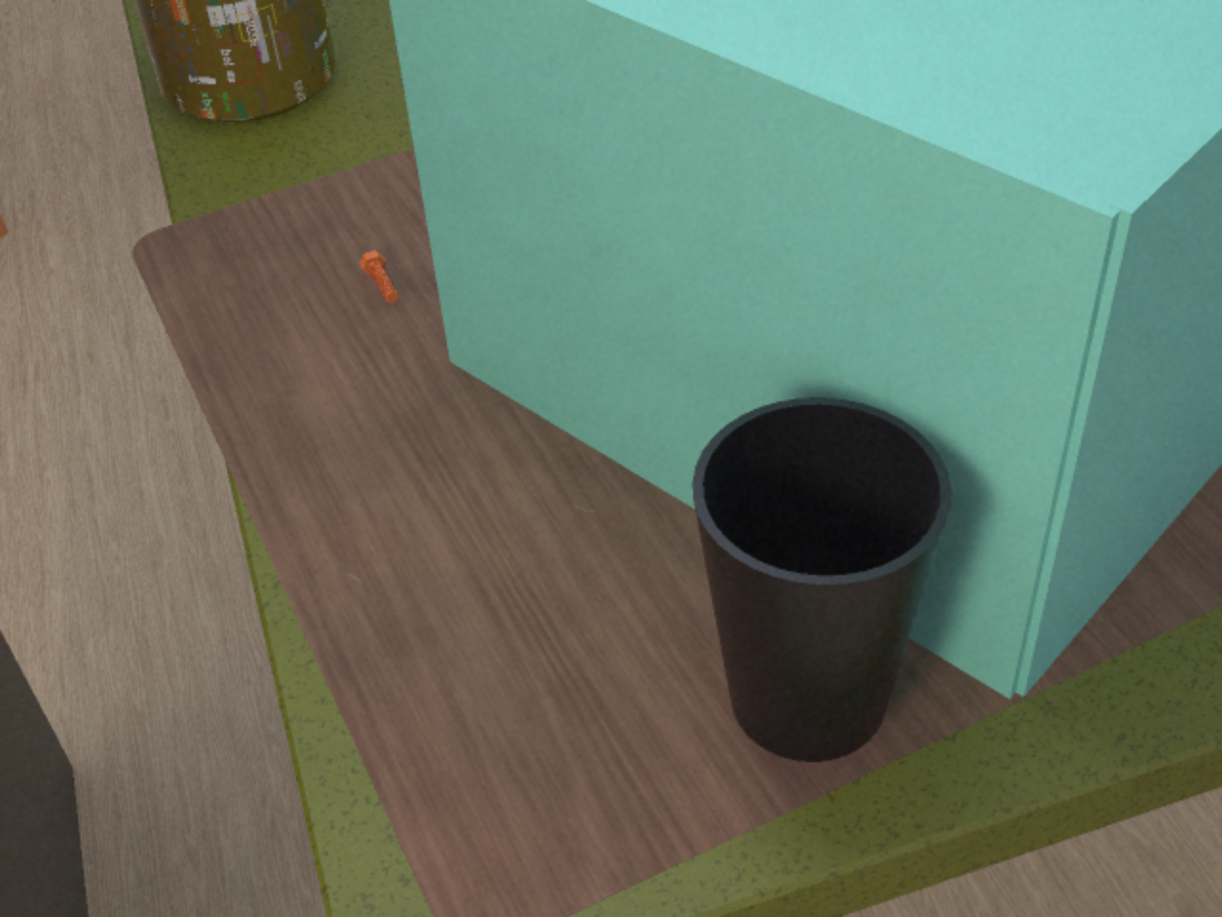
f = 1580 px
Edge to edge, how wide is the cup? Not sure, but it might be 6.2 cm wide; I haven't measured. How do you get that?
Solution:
Distance ~ 44.2 cm
Edge pixels: (701, 541), (918, 610)
Size in pixels = sqrt((918 - 701)**2 + (610 - 541)**2) = 228 px
Actual size = distance * size in pixels / focal length = 44.2 * 228 / 1580 = 6.4 cm
